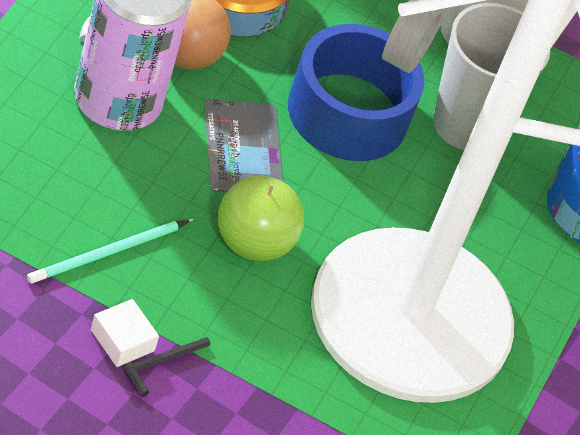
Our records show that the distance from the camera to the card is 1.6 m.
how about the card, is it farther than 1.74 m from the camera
no
